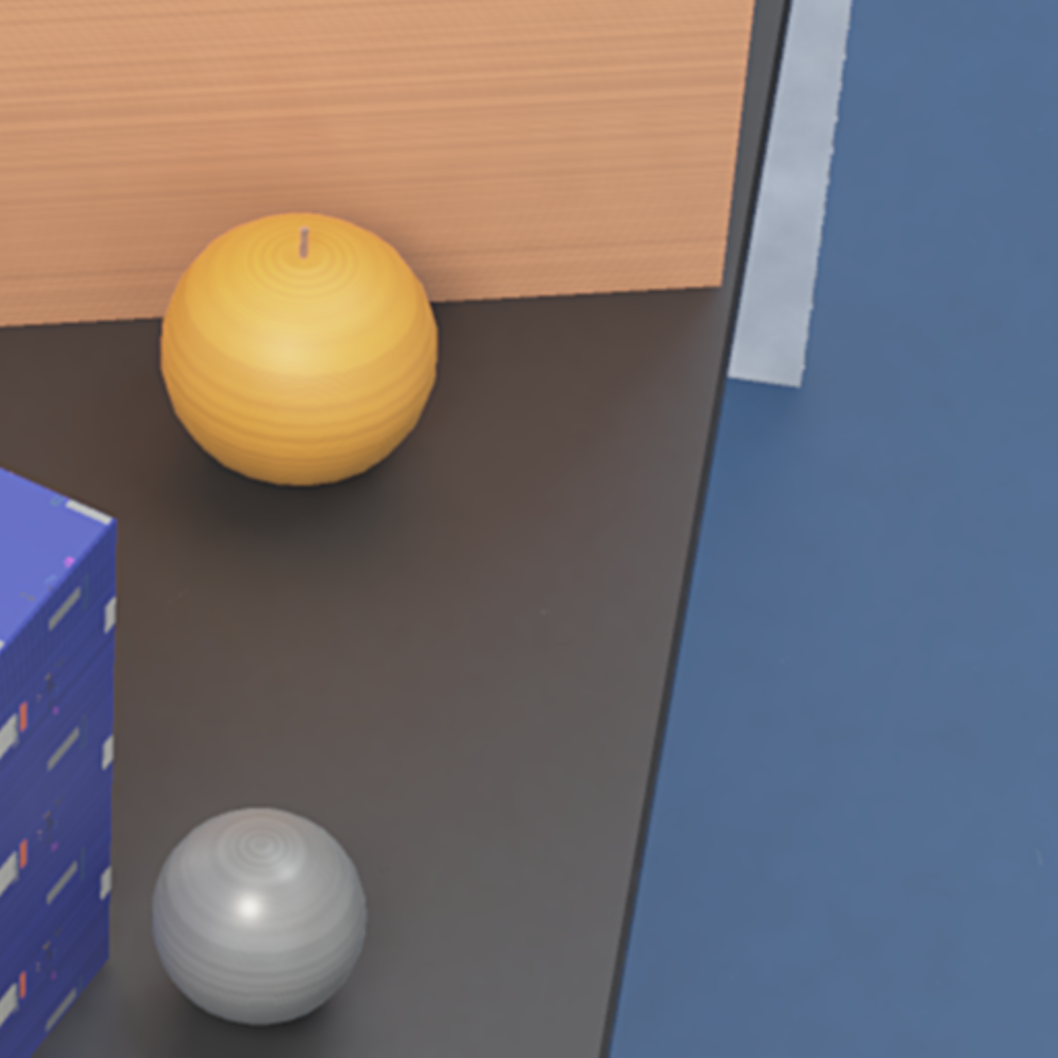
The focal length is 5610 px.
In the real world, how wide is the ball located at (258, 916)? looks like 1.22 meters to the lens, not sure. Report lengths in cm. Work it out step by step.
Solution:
Depth ≈ 146.9 cm
Opposite edges: (153, 915), (364, 915)
Span in pixels = 364 - 153 = 211 px
True span = depth * span in pixels / focal length = 146.9 * 211 / 5610 = 5.5 cm
